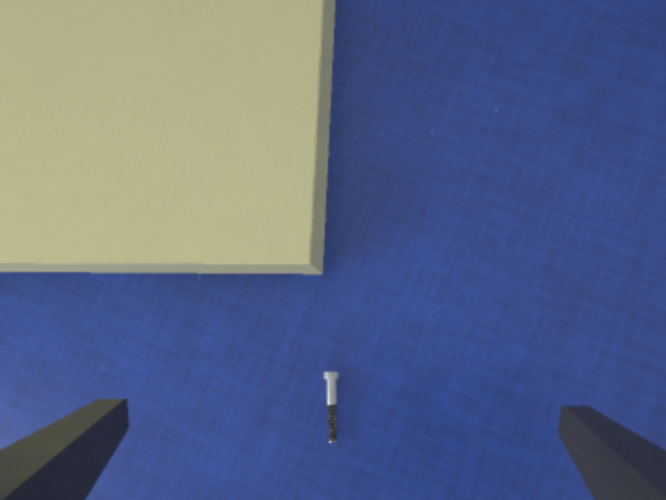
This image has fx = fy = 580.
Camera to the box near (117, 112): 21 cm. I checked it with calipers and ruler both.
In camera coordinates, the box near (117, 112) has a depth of 21 cm.
